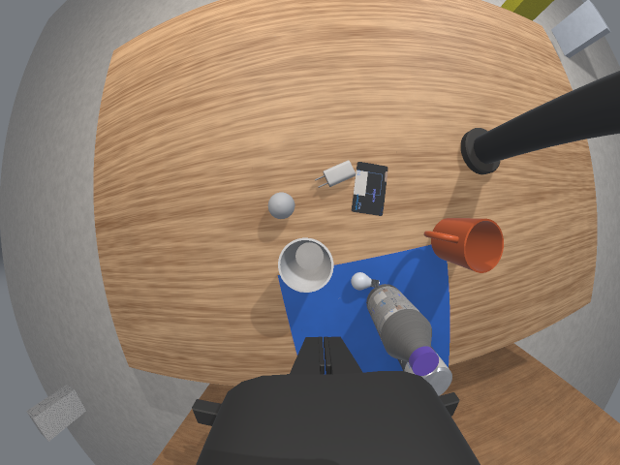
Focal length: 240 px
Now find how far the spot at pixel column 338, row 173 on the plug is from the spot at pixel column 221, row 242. Somewhere around 23.6 cm.
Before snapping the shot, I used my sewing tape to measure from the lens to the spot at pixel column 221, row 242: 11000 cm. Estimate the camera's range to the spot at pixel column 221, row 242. It looks closer to 41.2 cm, so I'd double-check that 11000 cm.
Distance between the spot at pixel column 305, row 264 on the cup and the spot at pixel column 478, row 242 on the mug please I get 29.8 cm.
